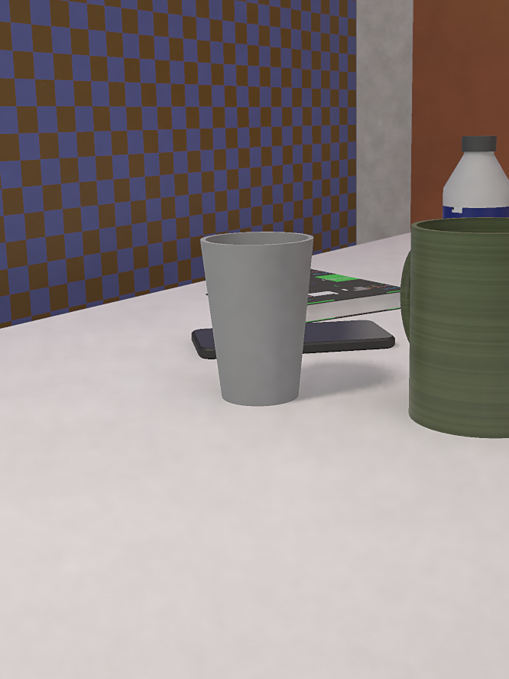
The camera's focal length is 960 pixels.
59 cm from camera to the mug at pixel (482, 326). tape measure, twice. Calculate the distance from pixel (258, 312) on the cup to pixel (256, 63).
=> I get 95 cm.
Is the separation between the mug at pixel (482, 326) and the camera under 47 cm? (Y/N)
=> N.
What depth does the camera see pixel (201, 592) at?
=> That's 42 cm.
